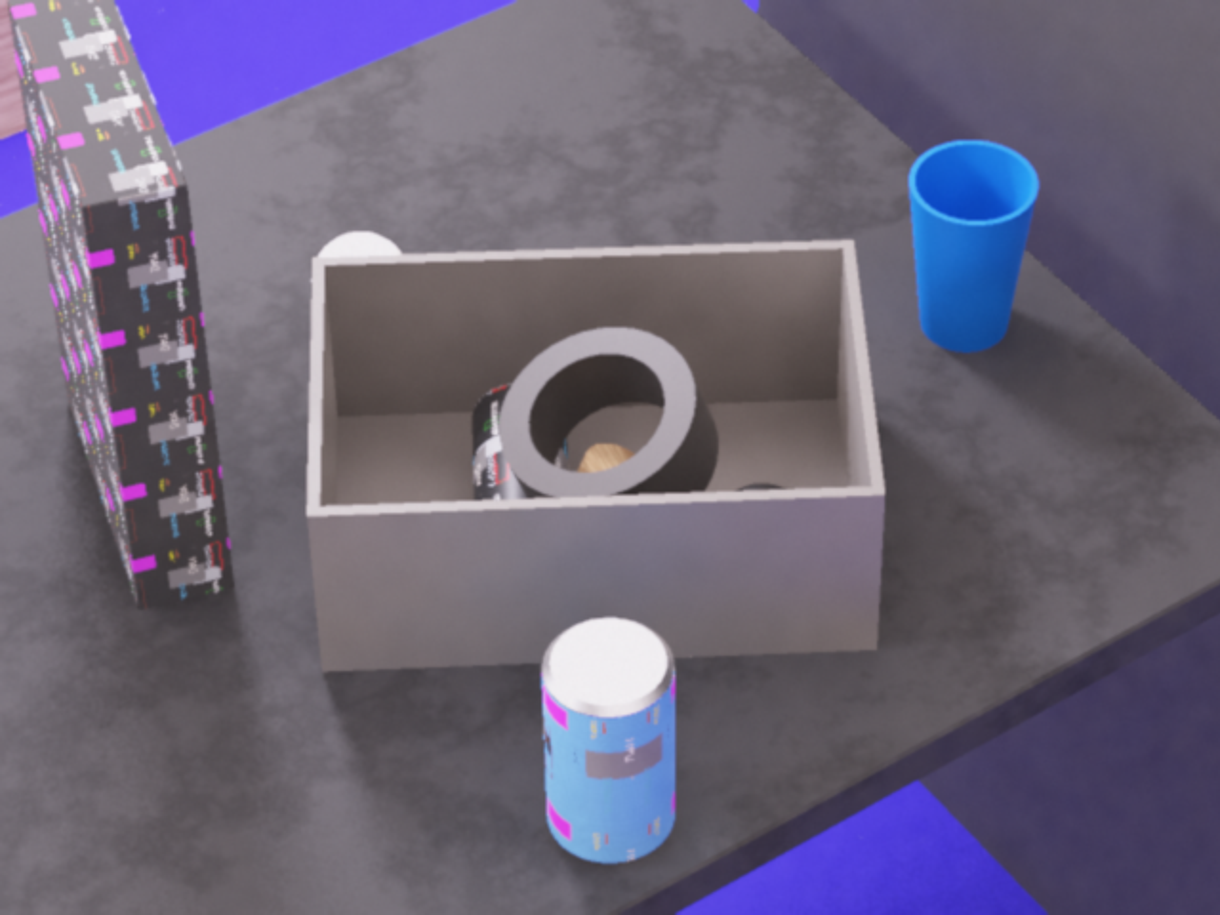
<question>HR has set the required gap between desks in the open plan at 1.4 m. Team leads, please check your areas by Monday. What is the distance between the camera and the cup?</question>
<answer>2.22 m</answer>
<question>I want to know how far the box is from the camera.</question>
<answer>1.98 m</answer>
